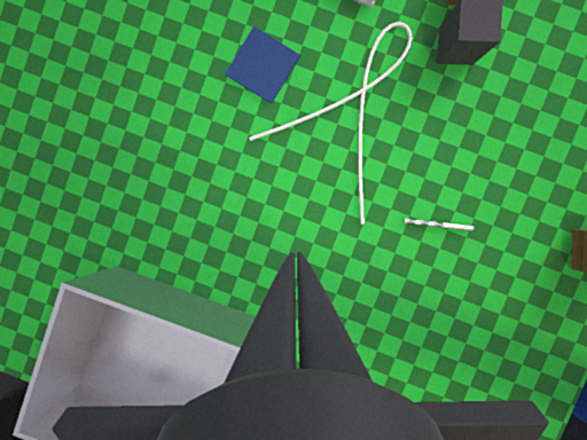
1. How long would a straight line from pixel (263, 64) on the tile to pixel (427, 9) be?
227 millimeters
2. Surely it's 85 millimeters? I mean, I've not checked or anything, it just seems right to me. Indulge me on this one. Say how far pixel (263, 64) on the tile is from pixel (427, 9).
227 millimeters
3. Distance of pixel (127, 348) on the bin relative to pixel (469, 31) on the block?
591 millimeters
